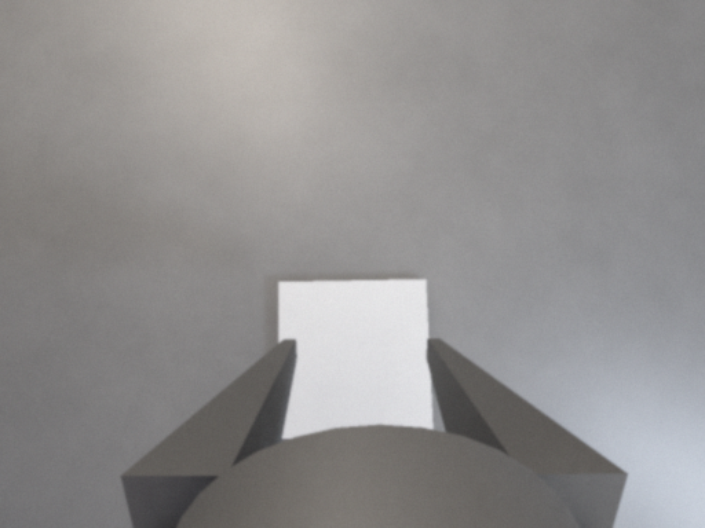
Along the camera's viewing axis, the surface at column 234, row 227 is 8.2 inches out.
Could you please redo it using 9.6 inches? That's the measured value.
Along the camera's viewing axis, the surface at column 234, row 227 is 9.6 inches out.
